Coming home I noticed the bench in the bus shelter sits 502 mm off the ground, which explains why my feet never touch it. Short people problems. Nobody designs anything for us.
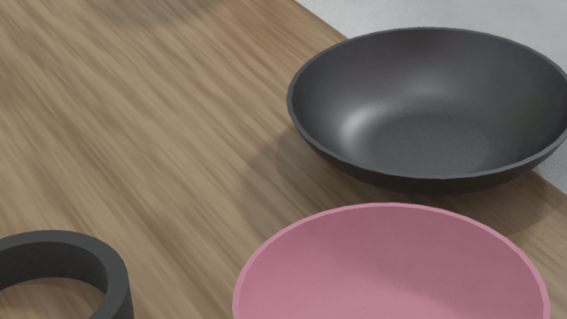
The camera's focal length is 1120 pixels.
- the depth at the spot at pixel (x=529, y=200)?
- 626 mm
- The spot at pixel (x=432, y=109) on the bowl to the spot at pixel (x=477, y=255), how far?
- 164 mm
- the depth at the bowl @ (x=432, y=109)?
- 701 mm
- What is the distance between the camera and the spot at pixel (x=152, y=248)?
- 606 mm
